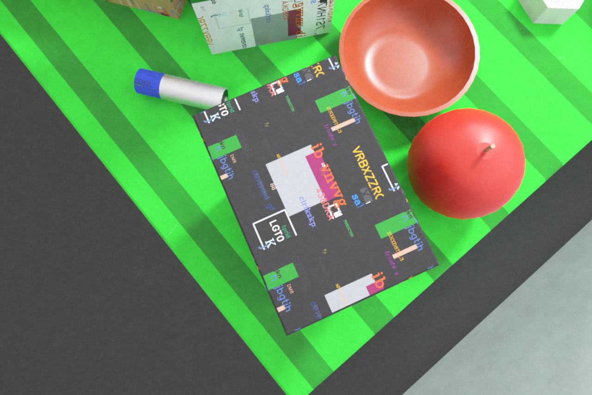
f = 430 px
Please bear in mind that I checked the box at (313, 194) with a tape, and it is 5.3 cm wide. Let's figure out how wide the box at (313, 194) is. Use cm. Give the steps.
Physical size = 5.3 cm (as stated)
Answer: 5.3 cm
